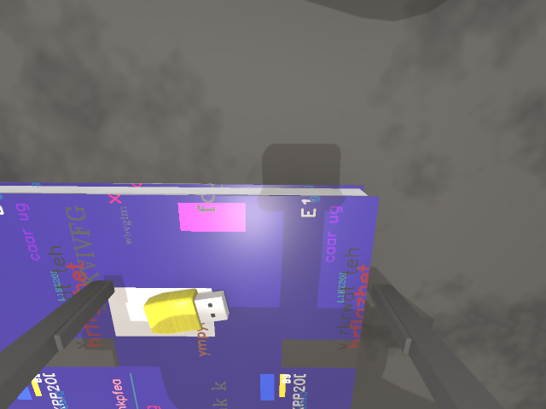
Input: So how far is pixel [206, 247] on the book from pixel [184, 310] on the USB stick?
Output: About 2.8 centimeters.
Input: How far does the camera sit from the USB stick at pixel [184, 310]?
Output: About 11.2 centimeters.
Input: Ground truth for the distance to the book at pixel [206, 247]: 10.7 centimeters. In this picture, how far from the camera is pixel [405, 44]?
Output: About 10.2 centimeters.
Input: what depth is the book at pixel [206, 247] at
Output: 10.7 centimeters.
